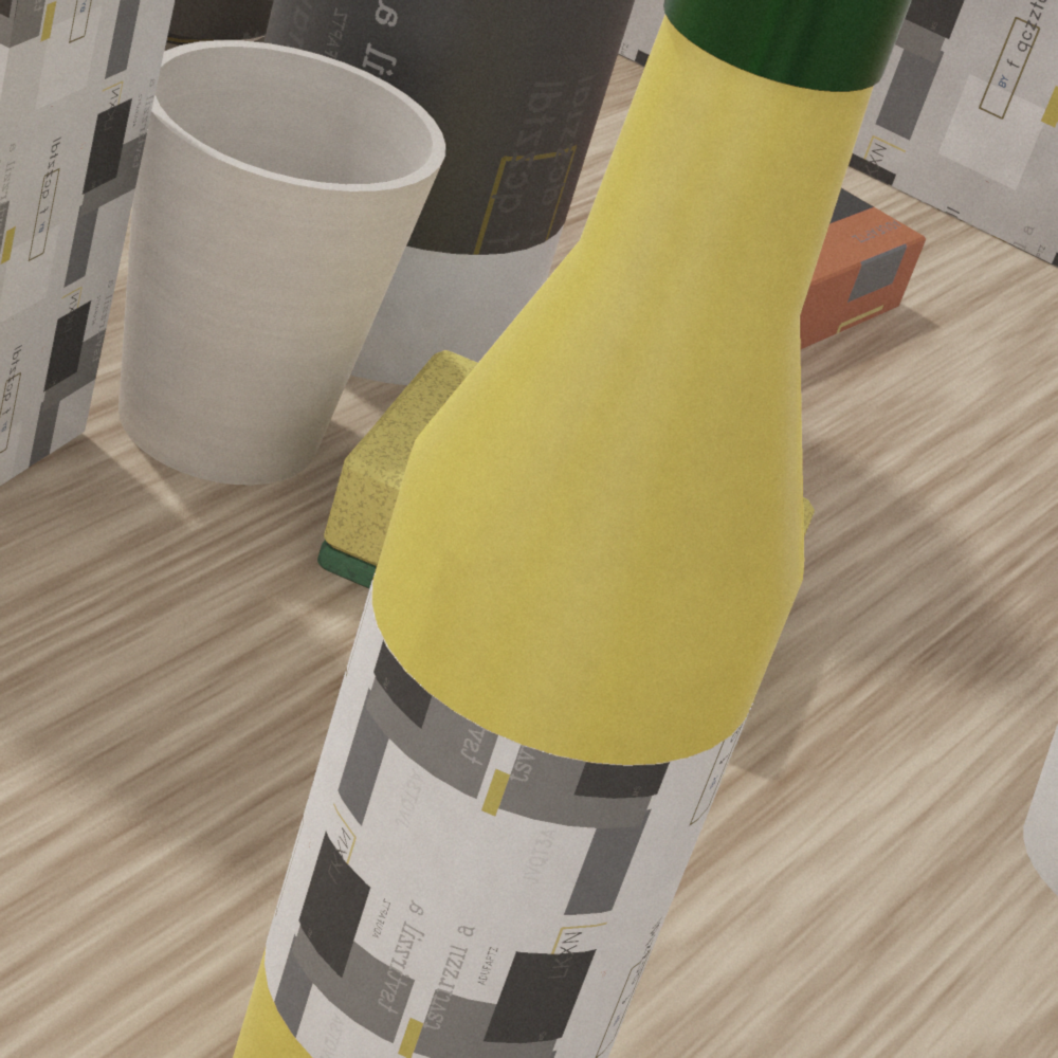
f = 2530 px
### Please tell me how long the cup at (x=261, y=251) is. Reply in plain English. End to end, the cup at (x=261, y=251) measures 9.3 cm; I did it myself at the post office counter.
The span of the cup at (x=261, y=251) along its longest direction is 9.3 cm.

